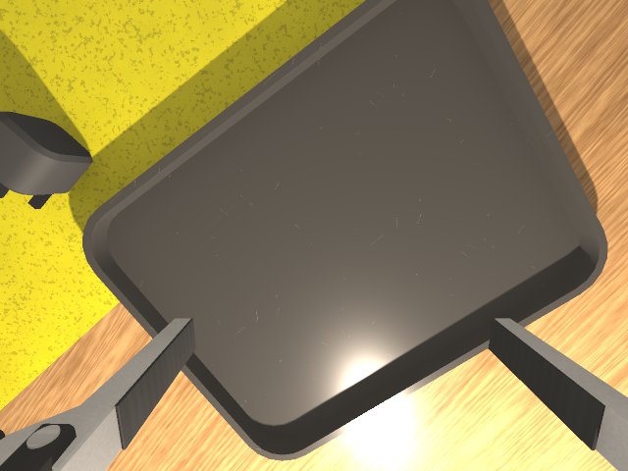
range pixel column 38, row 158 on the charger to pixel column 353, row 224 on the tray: 0.198 m
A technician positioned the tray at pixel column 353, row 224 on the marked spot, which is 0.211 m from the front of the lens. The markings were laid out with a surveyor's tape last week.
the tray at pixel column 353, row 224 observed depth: 0.211 m
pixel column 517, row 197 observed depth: 0.208 m
